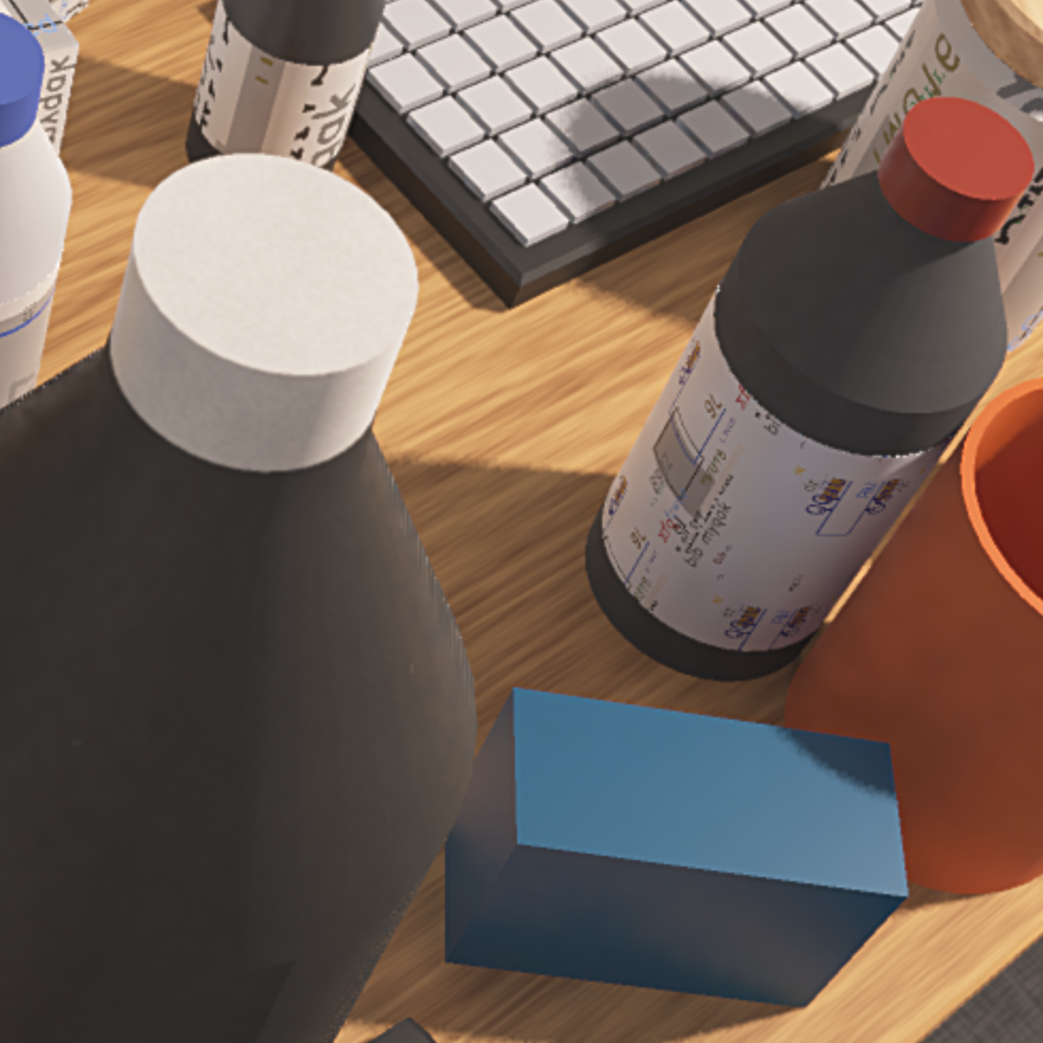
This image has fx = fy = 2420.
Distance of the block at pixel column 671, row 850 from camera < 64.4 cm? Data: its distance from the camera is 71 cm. no
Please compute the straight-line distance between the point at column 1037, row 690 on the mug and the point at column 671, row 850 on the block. Straight line: 12.4 cm.
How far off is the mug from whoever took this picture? The depth is 72.8 cm.
